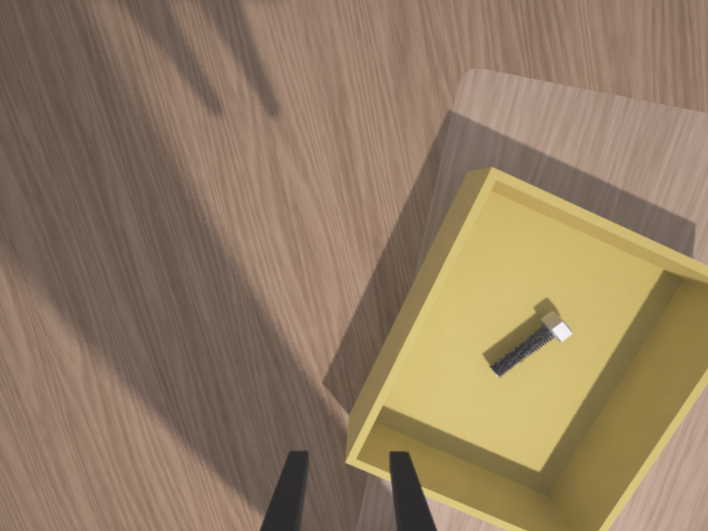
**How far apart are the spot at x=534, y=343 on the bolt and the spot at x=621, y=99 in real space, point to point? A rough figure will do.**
Approximately 17 cm

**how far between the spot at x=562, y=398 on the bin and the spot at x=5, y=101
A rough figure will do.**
Approximately 44 cm

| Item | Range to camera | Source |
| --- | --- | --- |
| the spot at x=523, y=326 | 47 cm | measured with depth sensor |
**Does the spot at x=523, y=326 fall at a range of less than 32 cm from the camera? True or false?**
False

